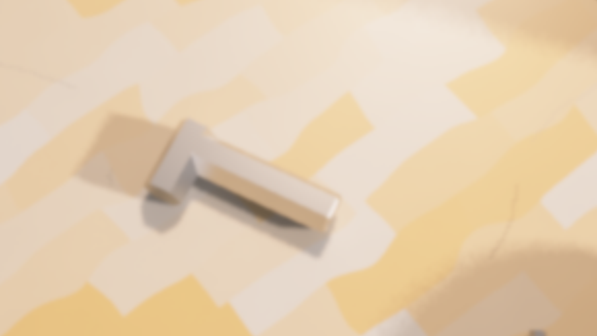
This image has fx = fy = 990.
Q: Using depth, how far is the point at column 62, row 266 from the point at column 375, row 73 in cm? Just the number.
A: 8.6
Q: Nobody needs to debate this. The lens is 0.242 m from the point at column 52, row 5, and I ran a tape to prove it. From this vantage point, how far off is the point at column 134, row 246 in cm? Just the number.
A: 21.9
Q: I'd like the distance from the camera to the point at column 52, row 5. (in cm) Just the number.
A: 24.2
